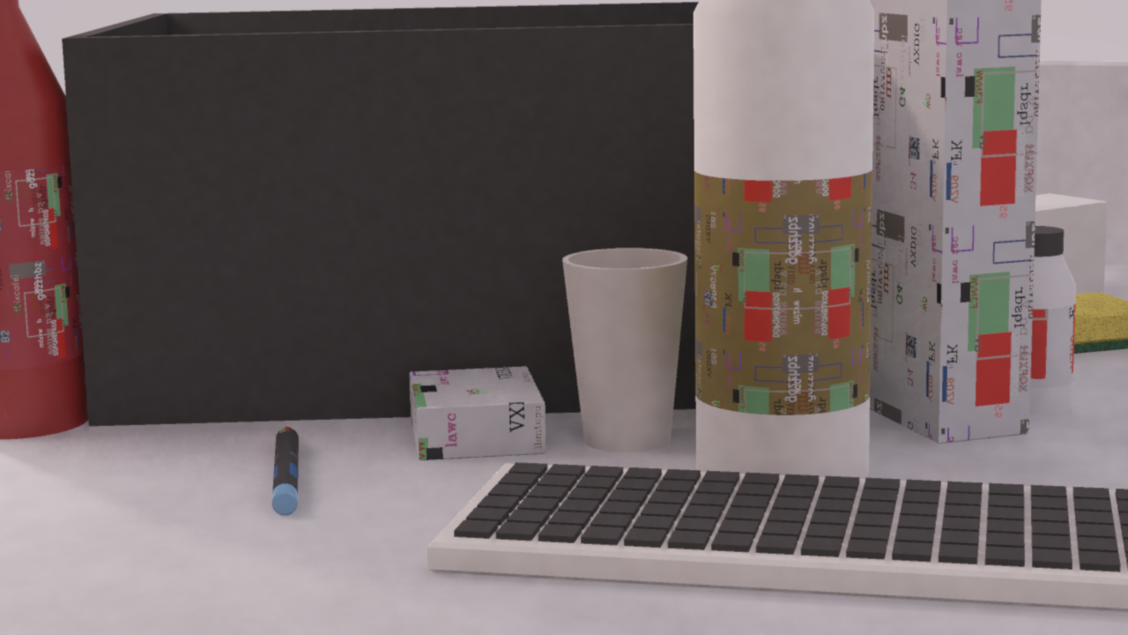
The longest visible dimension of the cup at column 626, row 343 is 11 centimetres.
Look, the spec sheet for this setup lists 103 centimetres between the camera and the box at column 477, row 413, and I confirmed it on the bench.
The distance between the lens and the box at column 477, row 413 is 103 centimetres.
